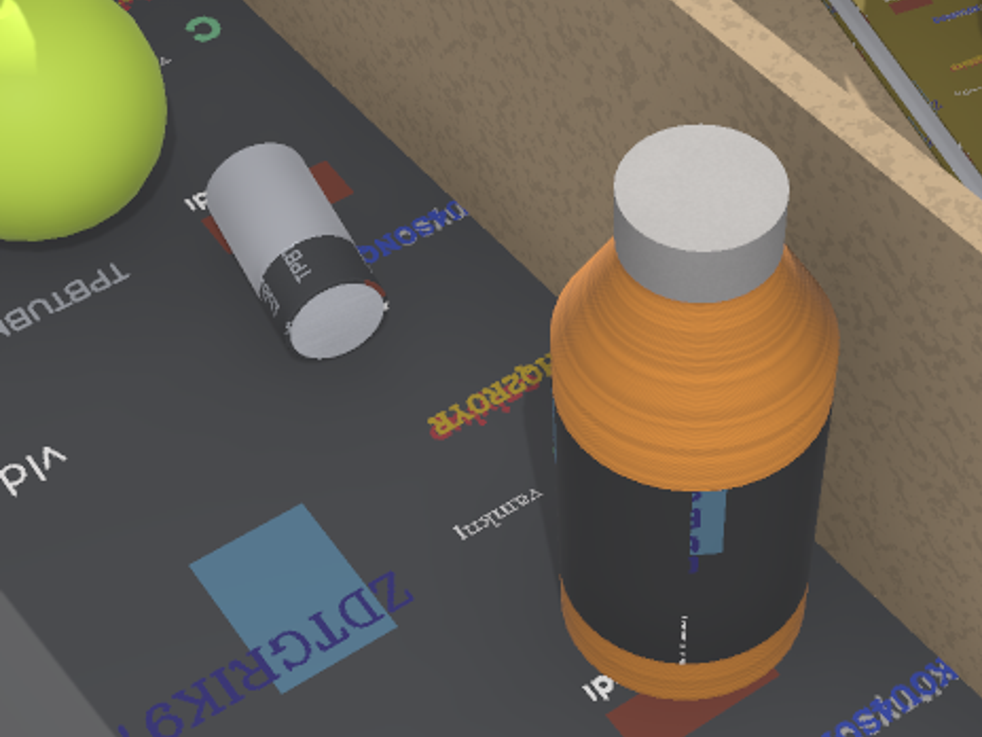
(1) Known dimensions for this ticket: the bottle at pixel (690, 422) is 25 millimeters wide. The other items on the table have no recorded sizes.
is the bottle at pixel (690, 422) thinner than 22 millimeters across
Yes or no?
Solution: No
